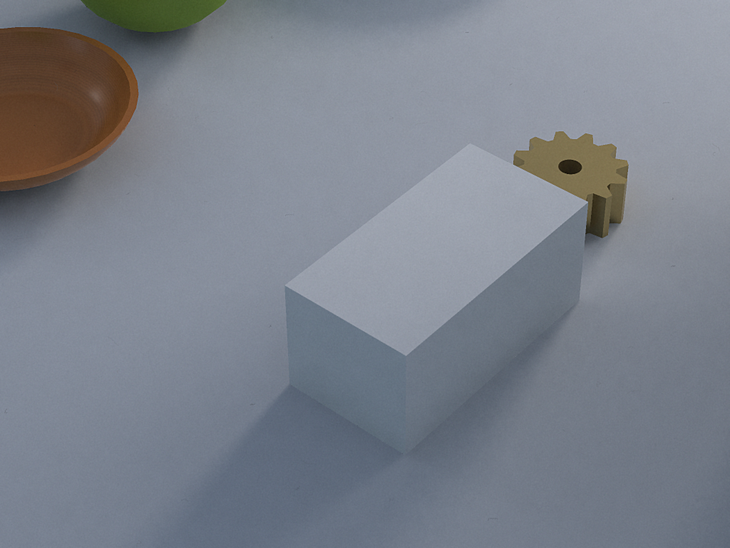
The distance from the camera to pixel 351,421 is 585 millimeters.
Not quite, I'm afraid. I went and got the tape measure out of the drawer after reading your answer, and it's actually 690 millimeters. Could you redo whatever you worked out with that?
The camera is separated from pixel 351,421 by 690 millimeters.
